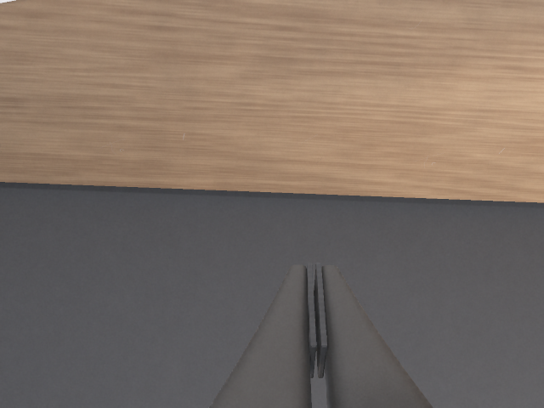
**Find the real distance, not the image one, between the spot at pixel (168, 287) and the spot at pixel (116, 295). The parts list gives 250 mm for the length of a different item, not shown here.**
48 mm

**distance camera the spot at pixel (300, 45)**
386 mm

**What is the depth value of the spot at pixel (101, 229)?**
511 mm

